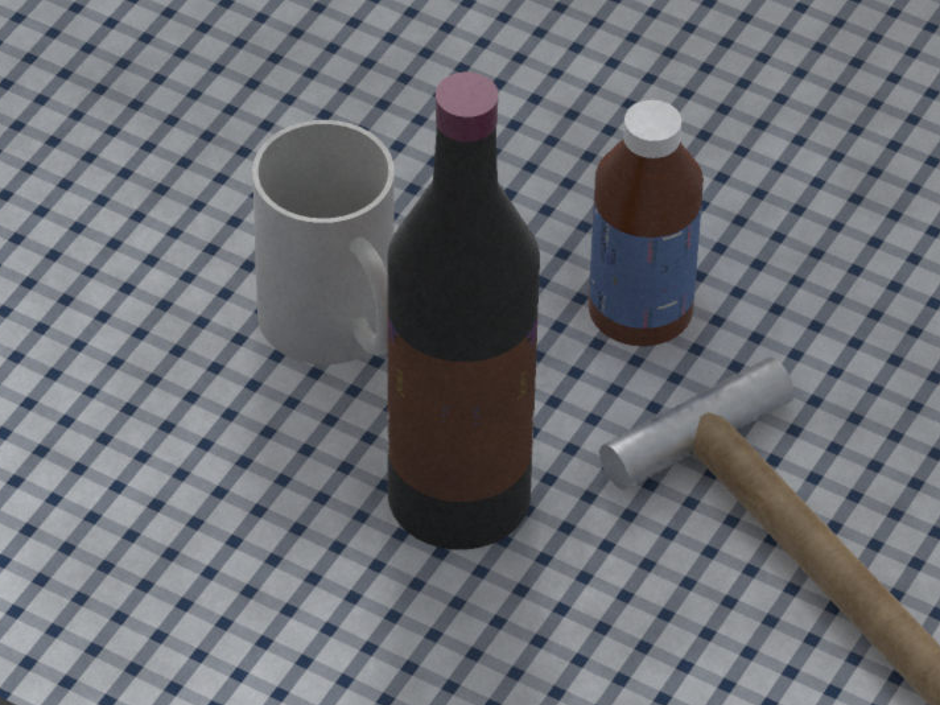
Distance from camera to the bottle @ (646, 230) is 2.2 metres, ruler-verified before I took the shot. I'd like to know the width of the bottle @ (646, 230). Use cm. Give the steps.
Distance ~ 220.0 cm (your figure)
Edges: (593, 219), (699, 226)
Span in pixels = sqrt((699 - 593)**2 + (226 - 219)**2) = 106 px
Focal length ~ 4340 px
Actual span = distance * span in pixels / focal length = 220.0 * 106 / 4340 = 5.4 cm
